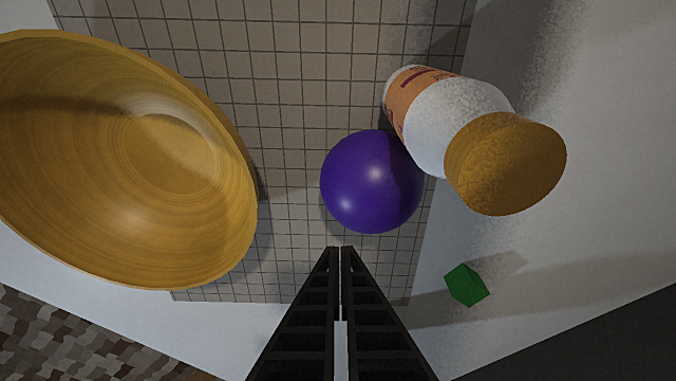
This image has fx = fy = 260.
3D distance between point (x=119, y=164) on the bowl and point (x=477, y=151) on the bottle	250 mm.
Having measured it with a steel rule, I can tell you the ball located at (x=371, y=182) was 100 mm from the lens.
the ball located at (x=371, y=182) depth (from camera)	100 mm.
